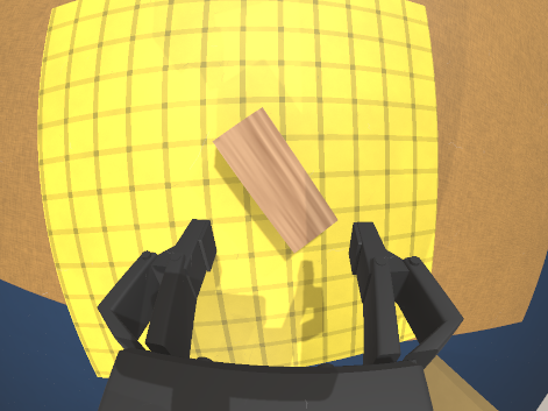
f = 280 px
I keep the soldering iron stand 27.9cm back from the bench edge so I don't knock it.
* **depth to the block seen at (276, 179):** 19.9cm
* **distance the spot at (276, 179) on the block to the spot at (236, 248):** 7.8cm
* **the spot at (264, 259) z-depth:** 24.7cm
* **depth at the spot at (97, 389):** 96.9cm
